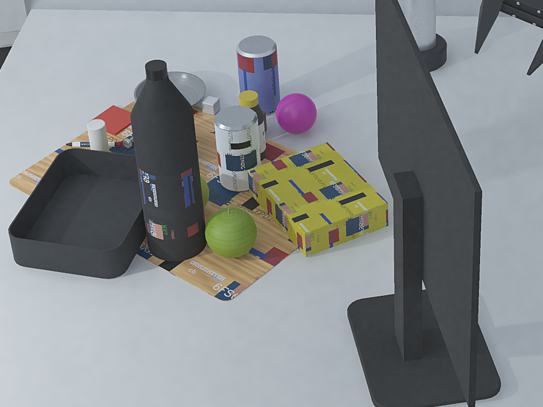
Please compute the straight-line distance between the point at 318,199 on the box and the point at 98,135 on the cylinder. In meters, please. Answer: 0.4 meters
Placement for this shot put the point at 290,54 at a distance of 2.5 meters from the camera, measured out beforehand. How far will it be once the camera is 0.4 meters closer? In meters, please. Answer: 2.1 meters
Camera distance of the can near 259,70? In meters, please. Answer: 2.3 meters
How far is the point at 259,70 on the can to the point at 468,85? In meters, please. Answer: 0.3 meters
